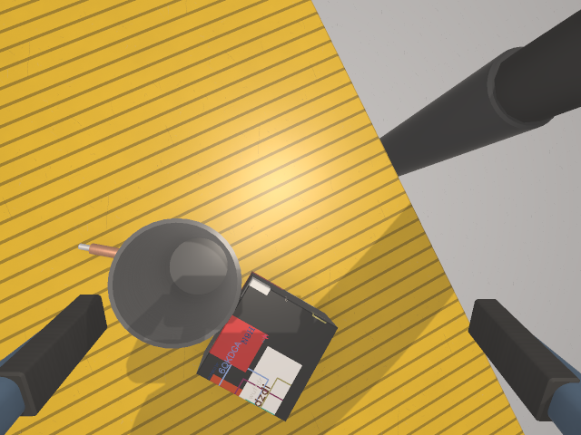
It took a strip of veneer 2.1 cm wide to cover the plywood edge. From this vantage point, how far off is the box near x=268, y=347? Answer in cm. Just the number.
27.8

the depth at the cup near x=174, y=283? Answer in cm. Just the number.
31.5

